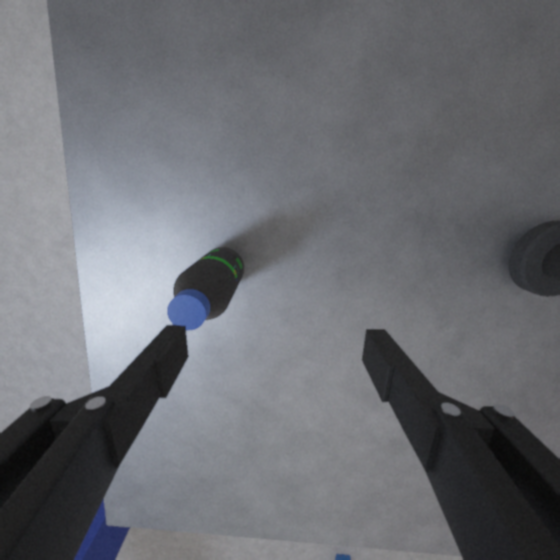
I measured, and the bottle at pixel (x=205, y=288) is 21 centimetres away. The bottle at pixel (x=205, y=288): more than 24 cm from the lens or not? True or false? False
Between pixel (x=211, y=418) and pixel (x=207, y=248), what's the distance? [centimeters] Approx. 25 cm
